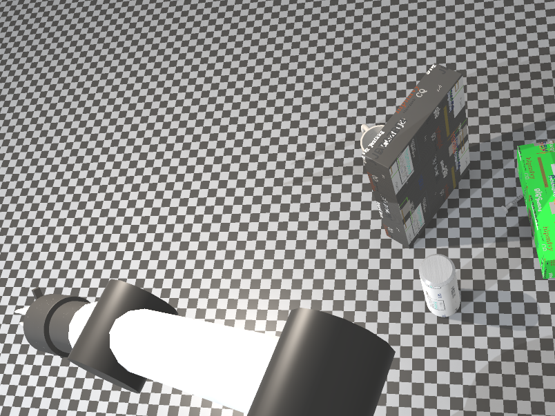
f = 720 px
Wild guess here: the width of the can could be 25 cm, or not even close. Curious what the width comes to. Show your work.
Depth ≈ 107.4 cm
Edges: (423, 289), (456, 281)
Apparent size = √((456 − 423)² + (289 − 281)²) = 34 px
Actual size = depth × apparent size / focal length = 107.4 × 34 / 720 = 5.1 cm
